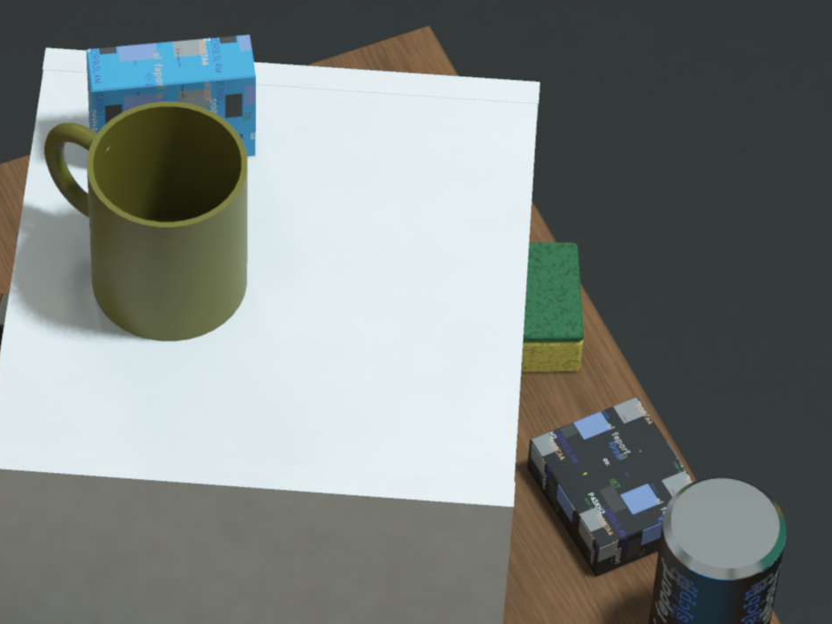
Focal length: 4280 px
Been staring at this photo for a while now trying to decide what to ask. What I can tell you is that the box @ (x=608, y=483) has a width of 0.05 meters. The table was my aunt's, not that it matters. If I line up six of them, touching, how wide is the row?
0.3 meters.
